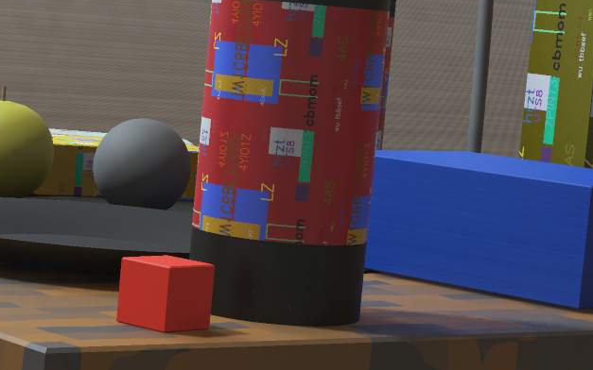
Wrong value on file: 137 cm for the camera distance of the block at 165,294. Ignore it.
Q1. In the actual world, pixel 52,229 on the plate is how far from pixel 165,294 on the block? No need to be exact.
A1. Roughly 32 cm

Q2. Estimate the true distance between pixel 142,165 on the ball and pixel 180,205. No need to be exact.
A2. Roughly 14 cm

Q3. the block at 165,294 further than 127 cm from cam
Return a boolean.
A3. False

